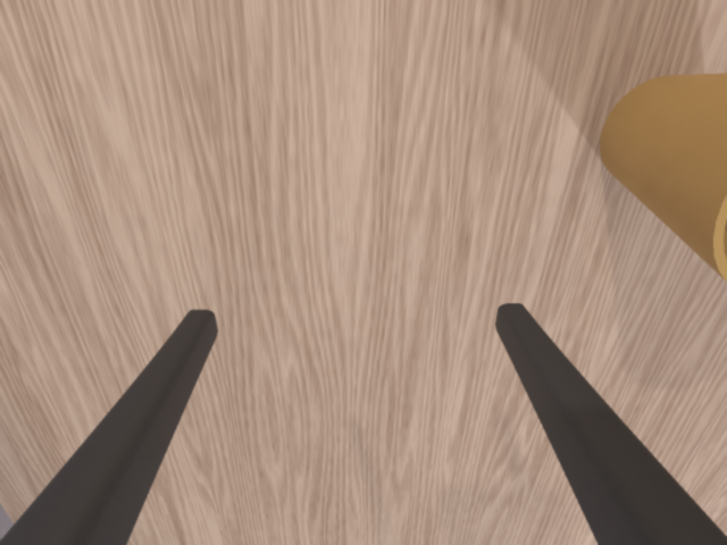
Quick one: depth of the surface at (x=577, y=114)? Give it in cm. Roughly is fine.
20 cm

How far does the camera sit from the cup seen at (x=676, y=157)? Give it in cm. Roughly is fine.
15 cm

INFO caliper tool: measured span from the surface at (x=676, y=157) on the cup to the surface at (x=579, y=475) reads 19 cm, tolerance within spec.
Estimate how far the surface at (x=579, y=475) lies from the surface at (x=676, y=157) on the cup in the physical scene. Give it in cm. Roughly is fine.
19 cm

